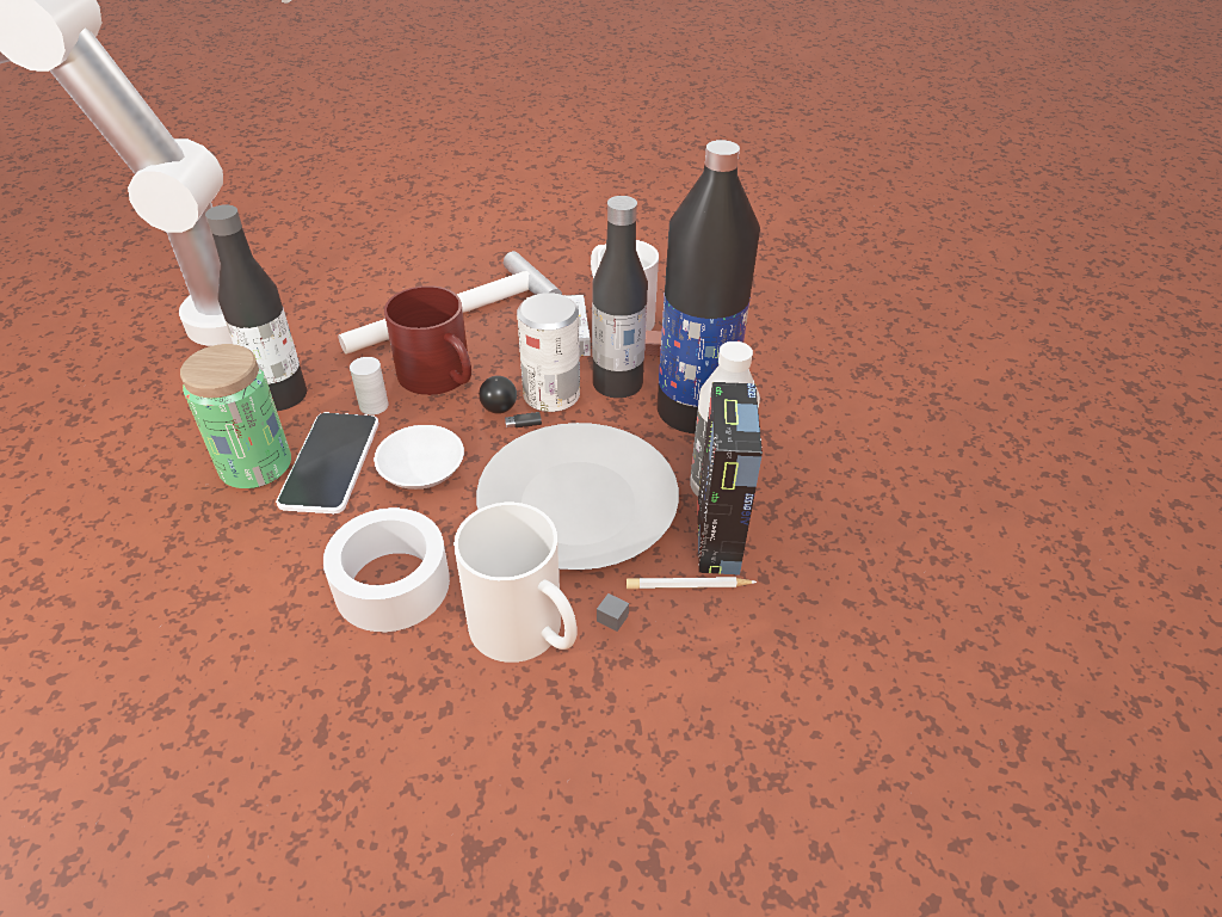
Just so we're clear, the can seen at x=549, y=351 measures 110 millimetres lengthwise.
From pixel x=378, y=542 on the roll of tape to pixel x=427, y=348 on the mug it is 207 millimetres.
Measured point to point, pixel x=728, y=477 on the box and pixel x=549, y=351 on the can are 237 millimetres apart.
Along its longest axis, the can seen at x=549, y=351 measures 110 millimetres.
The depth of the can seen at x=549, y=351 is 780 millimetres.
